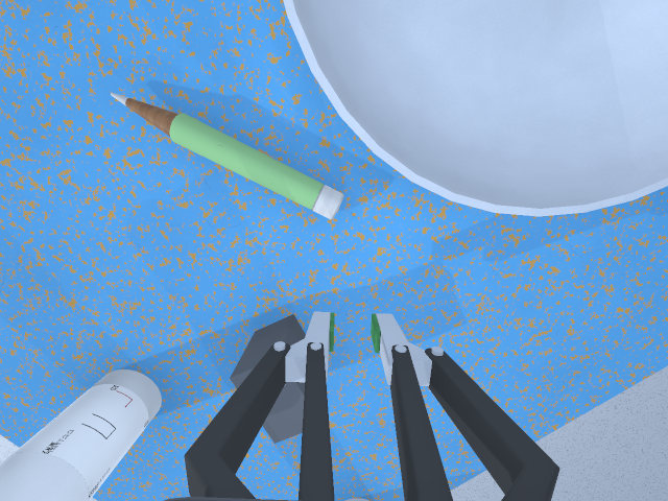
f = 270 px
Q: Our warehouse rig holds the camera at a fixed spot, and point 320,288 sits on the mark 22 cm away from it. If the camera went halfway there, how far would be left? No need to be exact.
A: 11 cm
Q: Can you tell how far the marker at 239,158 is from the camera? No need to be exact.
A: 18 cm
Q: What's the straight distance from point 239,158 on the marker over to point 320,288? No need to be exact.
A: 11 cm
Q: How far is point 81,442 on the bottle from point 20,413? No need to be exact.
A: 15 cm
